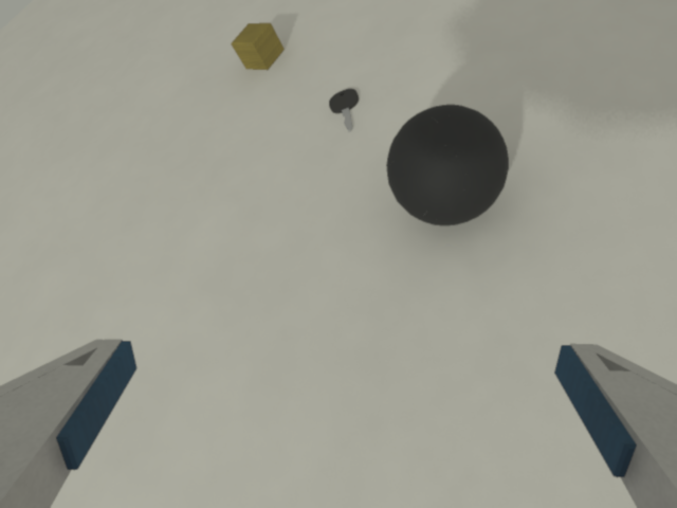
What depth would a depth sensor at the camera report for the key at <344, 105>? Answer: 39.5 cm
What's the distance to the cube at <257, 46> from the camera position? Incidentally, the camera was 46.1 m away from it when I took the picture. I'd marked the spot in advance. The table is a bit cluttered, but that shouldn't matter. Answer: About 46.1 cm, going by the photo. Is 46.1 m a typo?
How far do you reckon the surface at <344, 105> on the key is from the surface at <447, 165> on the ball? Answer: 17.8 cm
